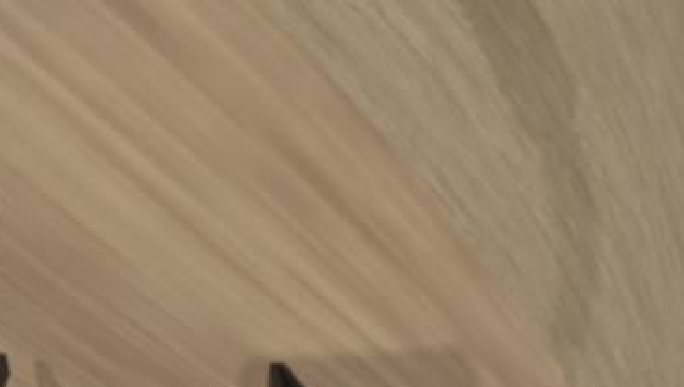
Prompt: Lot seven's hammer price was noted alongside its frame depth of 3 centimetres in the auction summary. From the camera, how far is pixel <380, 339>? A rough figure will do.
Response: 15 centimetres

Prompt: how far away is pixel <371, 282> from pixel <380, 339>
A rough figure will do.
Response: 2 centimetres

